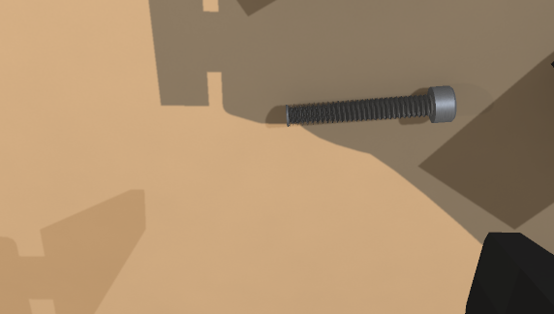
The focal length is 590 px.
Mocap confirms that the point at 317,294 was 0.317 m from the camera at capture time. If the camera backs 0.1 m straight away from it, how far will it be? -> 0.417 m
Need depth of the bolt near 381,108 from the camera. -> 0.23 m
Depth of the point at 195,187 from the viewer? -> 0.268 m
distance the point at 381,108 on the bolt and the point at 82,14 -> 0.118 m
